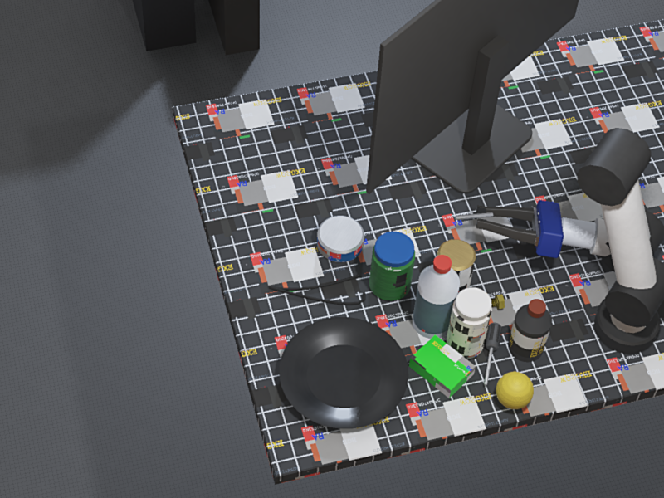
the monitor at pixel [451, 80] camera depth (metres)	2.54
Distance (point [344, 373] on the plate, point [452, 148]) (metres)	0.54
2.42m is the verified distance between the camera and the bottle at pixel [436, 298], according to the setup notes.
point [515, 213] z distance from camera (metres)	2.6
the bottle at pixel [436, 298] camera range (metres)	2.42
